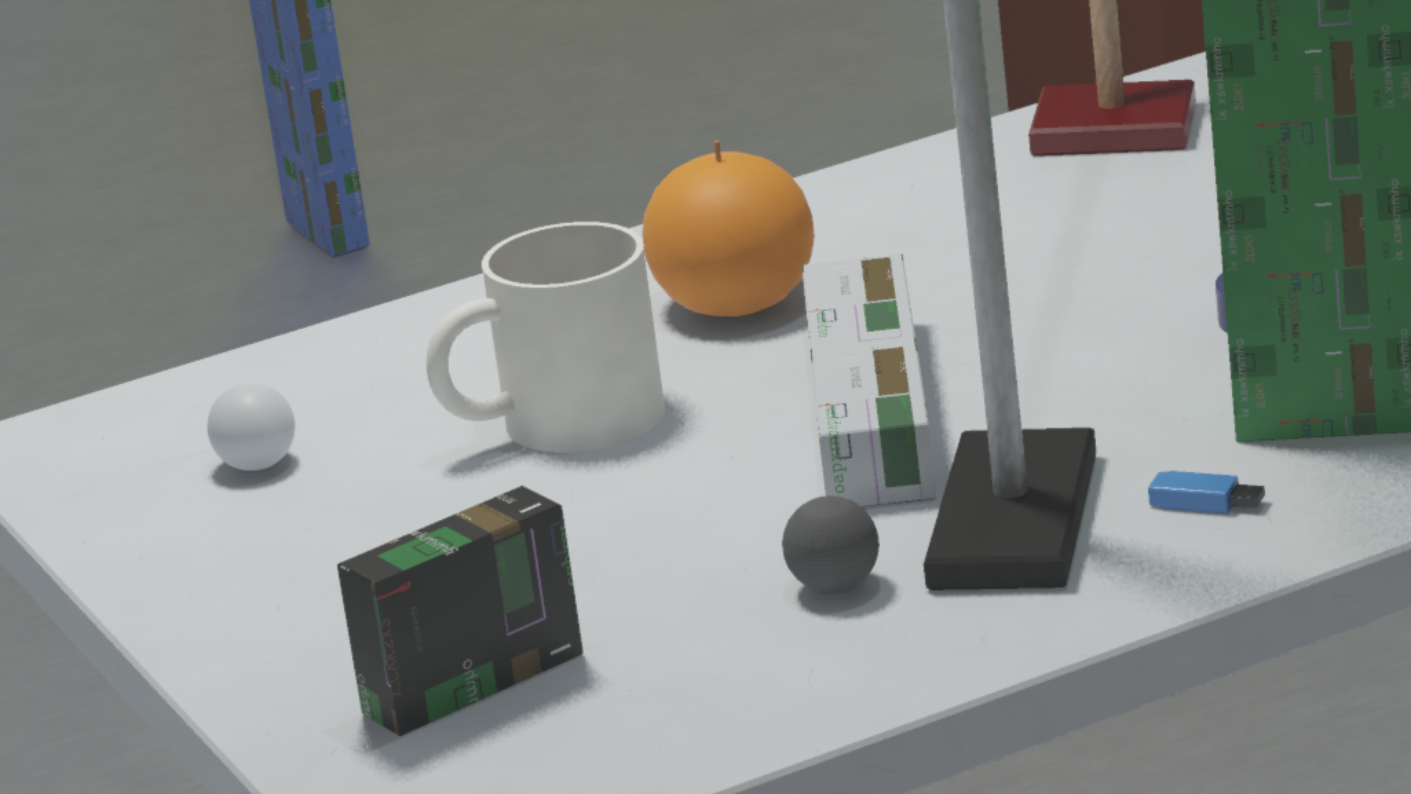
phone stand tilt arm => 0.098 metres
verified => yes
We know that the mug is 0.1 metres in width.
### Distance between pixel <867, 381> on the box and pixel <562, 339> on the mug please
0.14 metres

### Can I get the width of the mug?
0.1 metres

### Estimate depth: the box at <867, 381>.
1.87 metres

